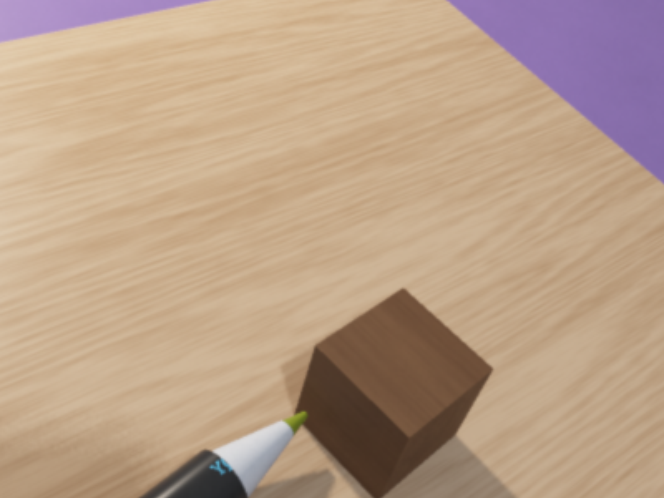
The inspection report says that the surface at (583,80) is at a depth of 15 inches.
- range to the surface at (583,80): 15 inches
